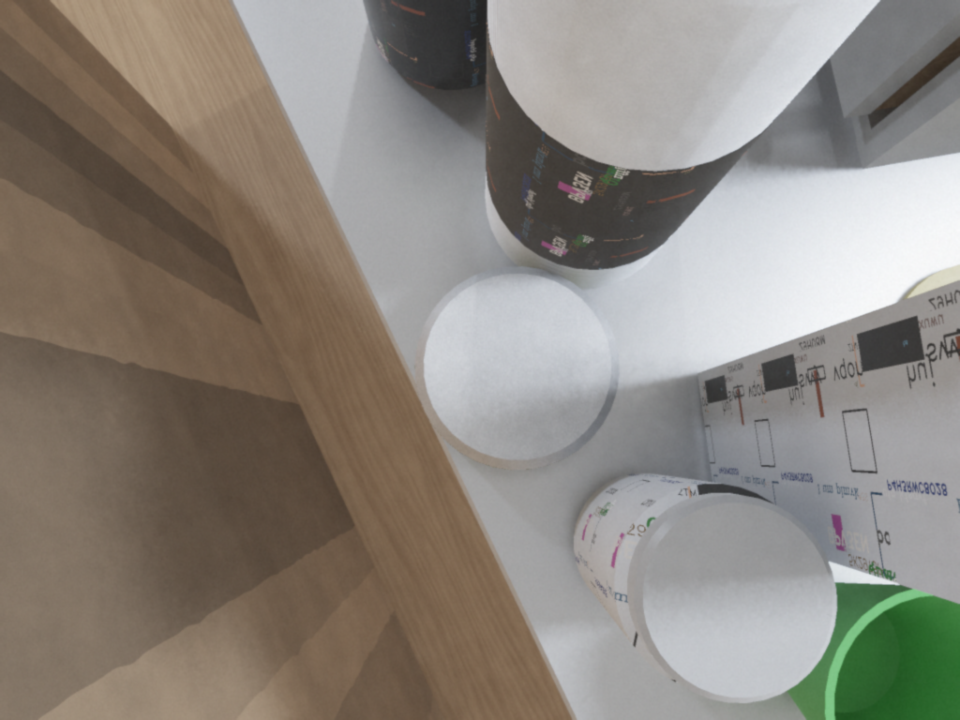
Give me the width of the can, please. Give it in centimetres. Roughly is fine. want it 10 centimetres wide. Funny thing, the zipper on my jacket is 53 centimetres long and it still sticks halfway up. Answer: Approximately 8 centimetres.
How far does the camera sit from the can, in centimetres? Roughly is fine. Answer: Approximately 32 centimetres.
